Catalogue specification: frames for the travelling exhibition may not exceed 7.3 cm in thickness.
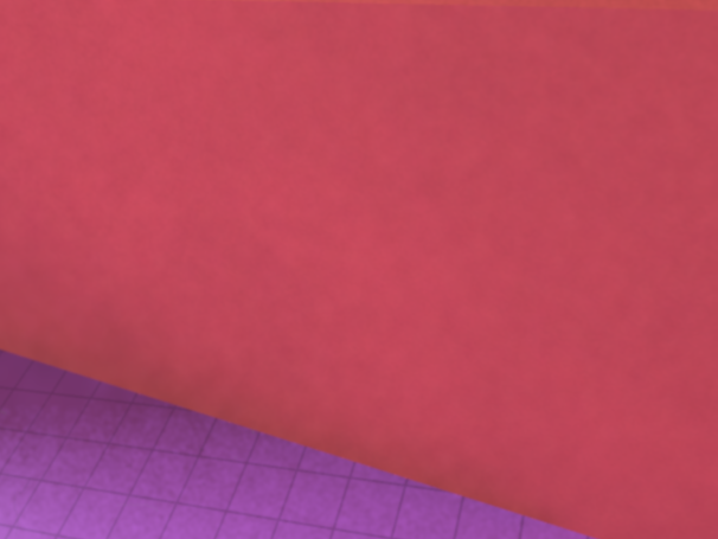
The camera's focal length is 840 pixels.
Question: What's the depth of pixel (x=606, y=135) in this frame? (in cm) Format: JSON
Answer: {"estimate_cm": 11.1}

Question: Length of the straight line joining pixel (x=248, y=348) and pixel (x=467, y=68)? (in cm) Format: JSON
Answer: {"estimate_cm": 9.8}

